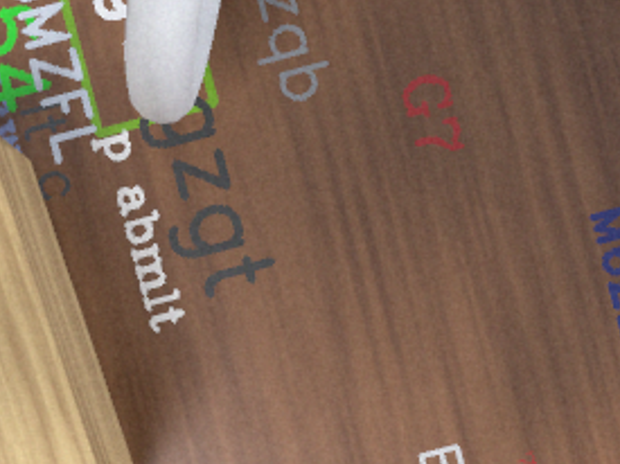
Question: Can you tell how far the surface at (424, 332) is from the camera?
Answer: approx. 22 centimetres

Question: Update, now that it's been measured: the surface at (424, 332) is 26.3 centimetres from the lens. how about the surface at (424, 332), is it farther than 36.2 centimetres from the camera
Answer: no

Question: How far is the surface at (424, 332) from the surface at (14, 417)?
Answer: approx. 10.3 centimetres

